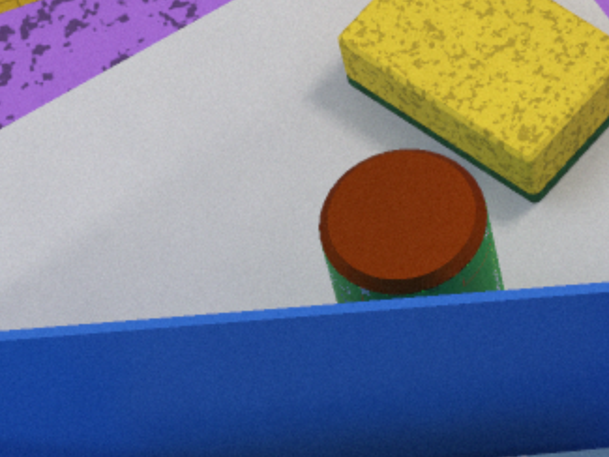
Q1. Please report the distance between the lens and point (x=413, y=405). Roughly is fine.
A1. 177 centimetres

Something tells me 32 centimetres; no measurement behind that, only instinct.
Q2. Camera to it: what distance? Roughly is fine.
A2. 177 centimetres

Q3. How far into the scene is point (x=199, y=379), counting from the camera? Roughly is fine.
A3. 175 centimetres

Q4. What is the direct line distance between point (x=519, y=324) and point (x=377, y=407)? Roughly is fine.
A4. 8 centimetres

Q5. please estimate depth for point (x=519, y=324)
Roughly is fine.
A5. 172 centimetres

